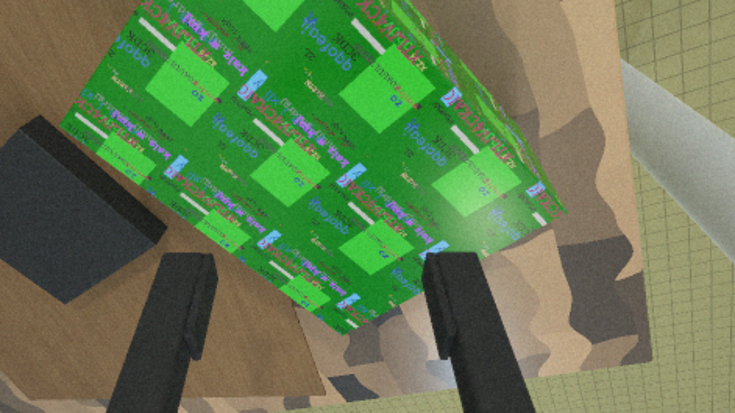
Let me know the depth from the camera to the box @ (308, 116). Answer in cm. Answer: 17.4
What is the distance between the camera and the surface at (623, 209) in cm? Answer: 30.1
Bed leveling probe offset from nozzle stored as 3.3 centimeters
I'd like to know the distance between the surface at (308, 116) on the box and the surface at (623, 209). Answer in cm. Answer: 22.7
